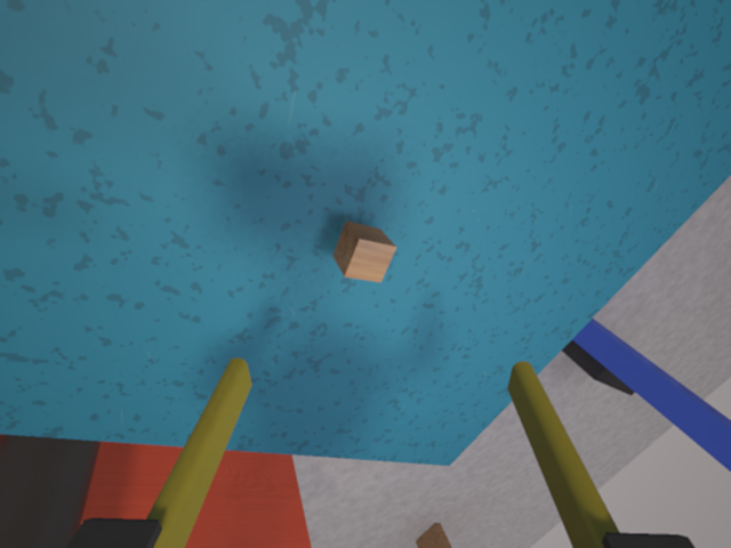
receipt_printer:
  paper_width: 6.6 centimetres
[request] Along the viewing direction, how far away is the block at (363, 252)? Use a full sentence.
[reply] Along the camera's viewing axis, the block at (363, 252) is 20.5 centimetres out.
